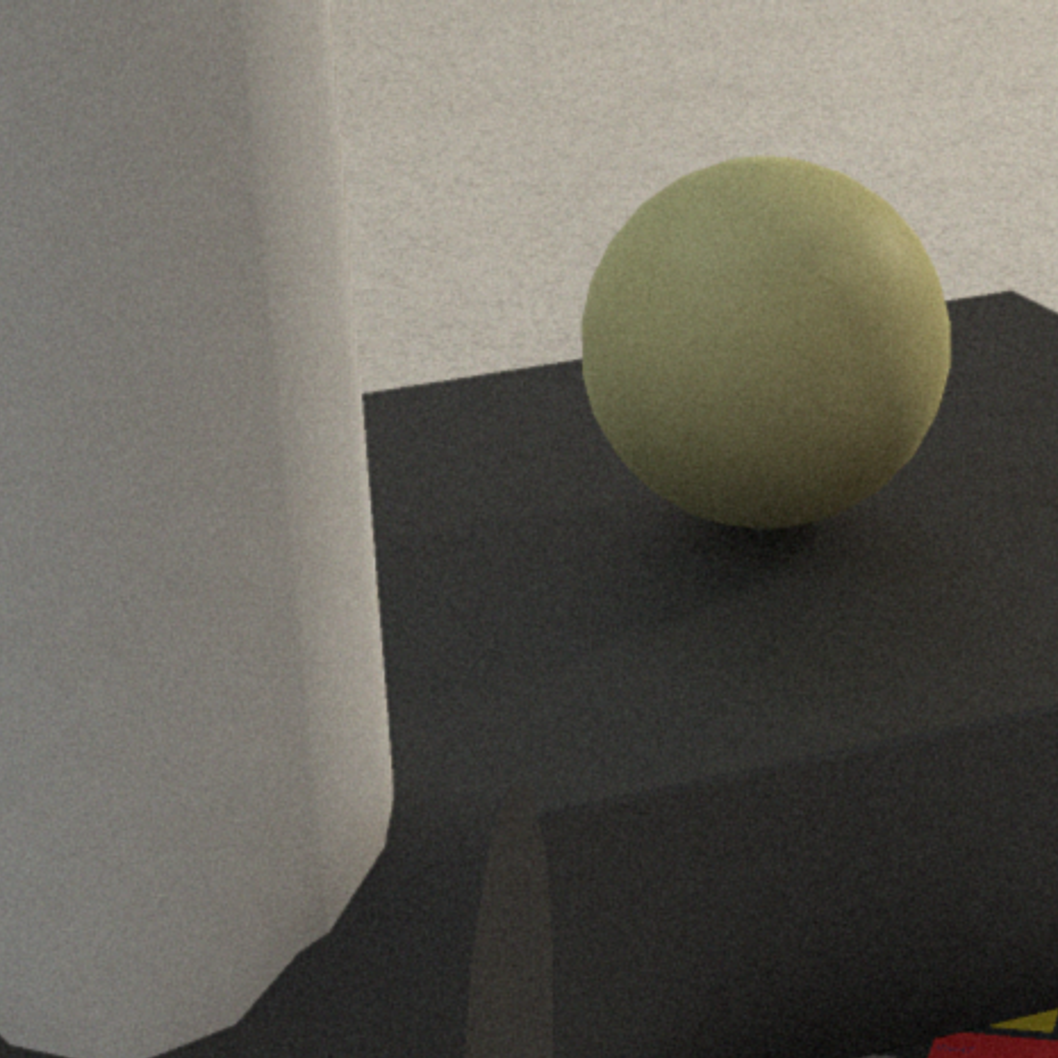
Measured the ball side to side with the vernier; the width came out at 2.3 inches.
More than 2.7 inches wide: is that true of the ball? Nope.
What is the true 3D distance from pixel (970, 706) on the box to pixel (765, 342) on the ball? About 2.8 inches.
